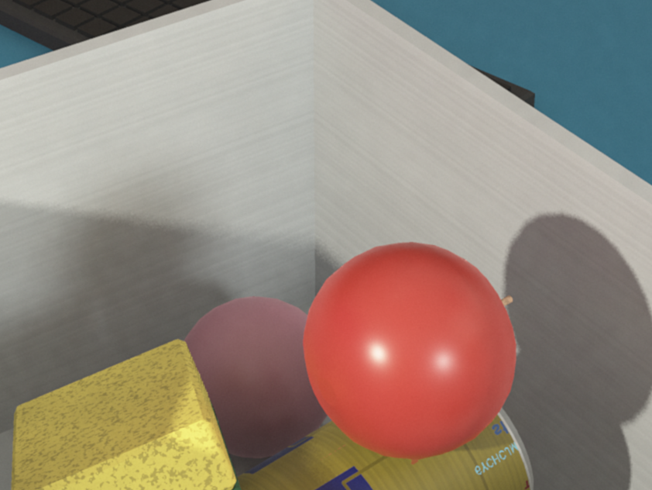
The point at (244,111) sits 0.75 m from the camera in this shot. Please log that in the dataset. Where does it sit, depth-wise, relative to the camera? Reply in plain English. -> From what you told me, 0.75 m.
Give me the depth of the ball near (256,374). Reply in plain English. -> Depth: 0.704 m.
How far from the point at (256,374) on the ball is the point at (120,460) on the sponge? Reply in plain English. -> I get 0.144 m.
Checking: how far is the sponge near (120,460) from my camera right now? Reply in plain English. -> The depth is 0.566 m.
